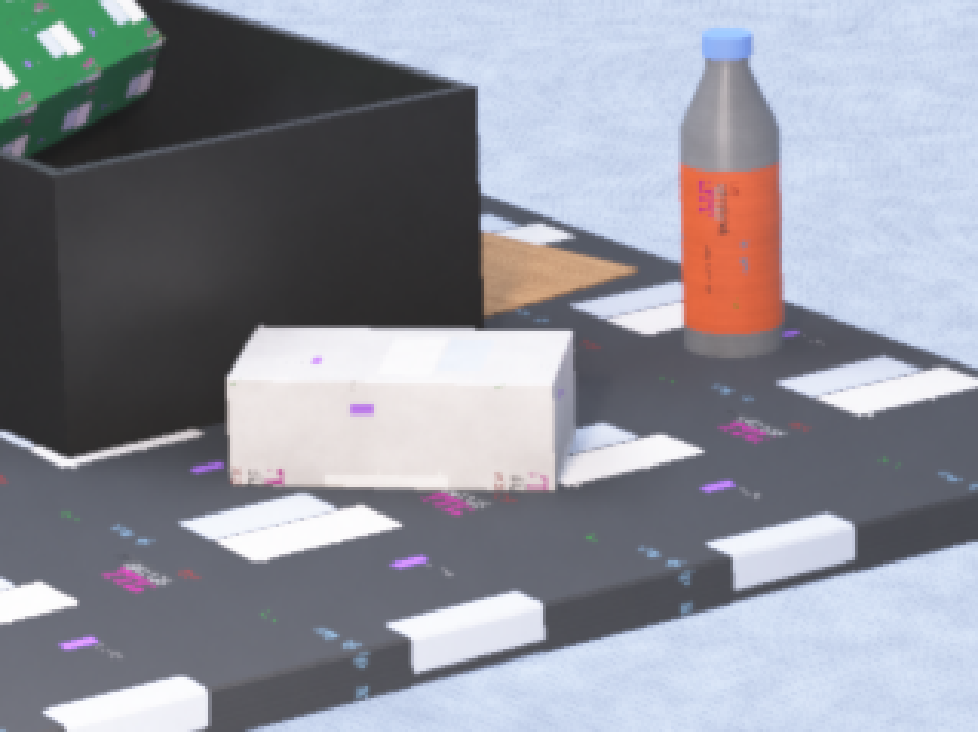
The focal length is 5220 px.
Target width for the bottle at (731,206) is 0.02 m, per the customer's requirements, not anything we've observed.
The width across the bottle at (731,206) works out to 0.06 m.
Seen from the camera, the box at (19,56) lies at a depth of 3.26 m.
